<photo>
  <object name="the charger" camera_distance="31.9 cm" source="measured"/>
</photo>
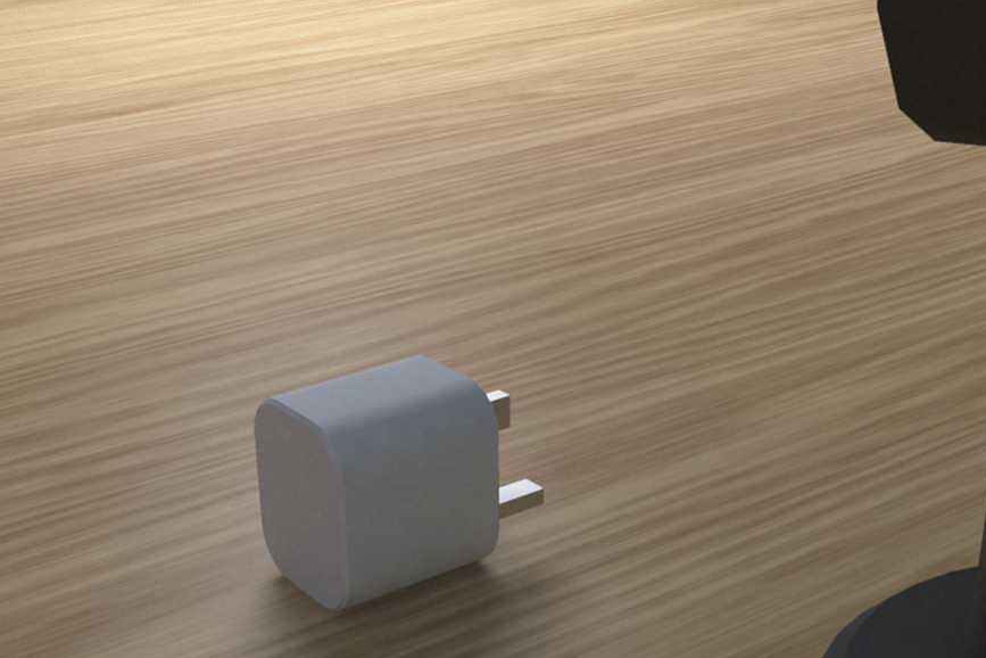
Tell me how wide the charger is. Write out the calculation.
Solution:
Distance = 31.9 cm (your figure)
Edge pixels: (262, 519), (499, 434)
Size in pixels = √((499 - 262)² + (519 - 434)²) = 252 px
Focal length ≈ 1460 px
Actual size = distance × size in pixels / focal length = 31.9 × 252 / 1460 = 5.5 cm
